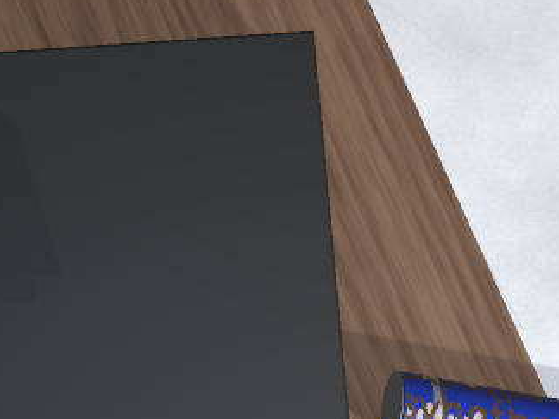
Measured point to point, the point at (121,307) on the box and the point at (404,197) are 84 millimetres apart.
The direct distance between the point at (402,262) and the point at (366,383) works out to 33 millimetres.
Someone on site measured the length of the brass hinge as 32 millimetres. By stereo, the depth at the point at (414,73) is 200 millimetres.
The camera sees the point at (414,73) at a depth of 200 millimetres.
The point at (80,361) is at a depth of 149 millimetres.
